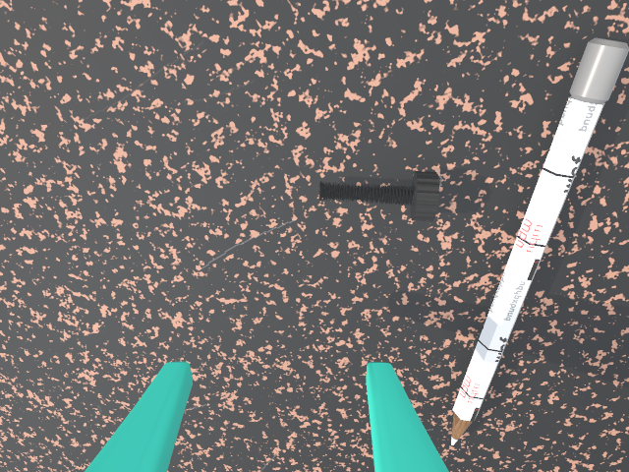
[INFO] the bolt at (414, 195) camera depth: 116 millimetres
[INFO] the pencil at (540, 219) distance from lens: 117 millimetres
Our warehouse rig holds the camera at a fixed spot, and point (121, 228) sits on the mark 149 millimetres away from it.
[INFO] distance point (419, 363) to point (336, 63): 99 millimetres
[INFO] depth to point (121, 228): 149 millimetres
